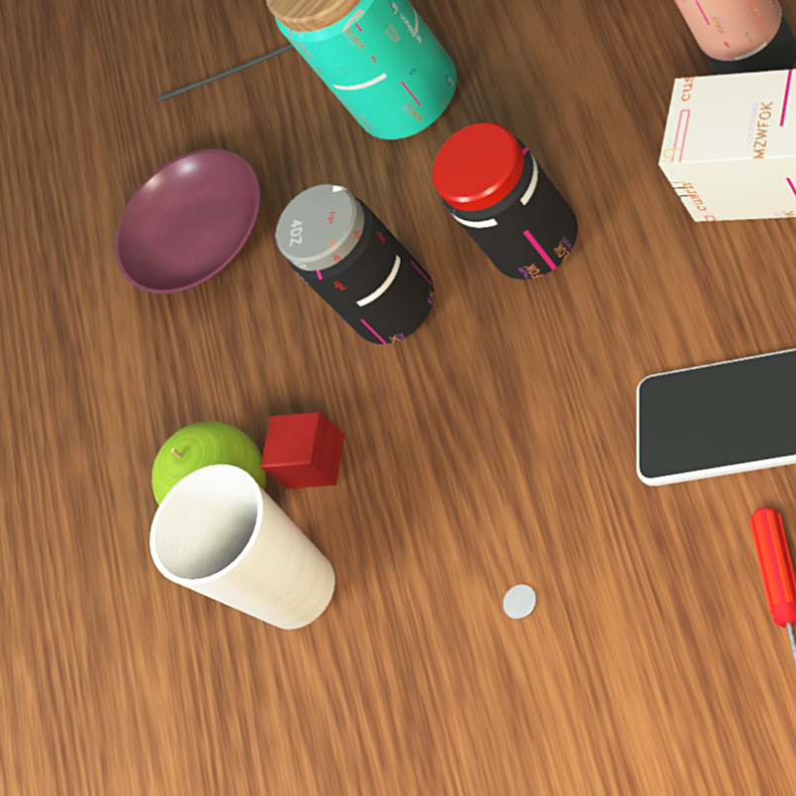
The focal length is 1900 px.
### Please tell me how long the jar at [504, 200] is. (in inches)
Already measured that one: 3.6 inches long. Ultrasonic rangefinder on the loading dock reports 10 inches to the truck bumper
3.6 inches

